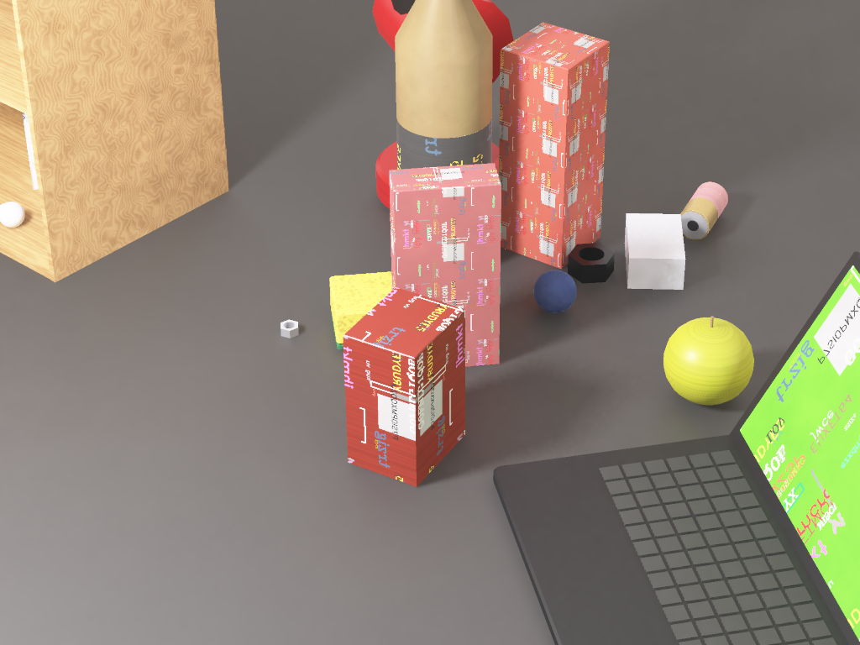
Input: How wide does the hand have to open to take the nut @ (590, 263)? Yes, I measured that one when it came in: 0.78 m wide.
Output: I think there's been a mix-up: it looks like 0.04 m, not 0.78 m.
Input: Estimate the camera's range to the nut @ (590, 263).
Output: about 1.82 m
